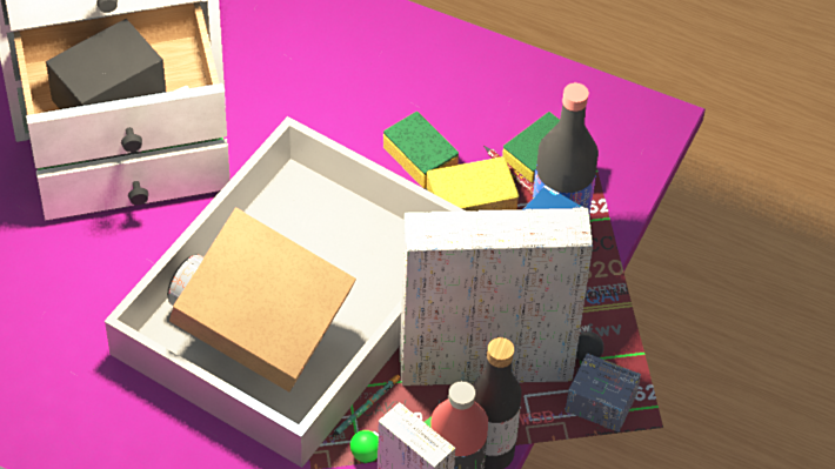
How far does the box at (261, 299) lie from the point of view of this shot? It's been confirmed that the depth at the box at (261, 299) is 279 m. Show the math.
279 m can't be right, so I'll go by the picture.
Real size ≈ 17.6 cm
Edges: (201, 263), (323, 335)
Apparent size = √((323 − 201)² + (335 − 263)²) = 142 px
Focal length ≈ 2270 px
Depth = focal length × real size / apparent size = 2270 × 17.6 / 142 = 281.4 cm
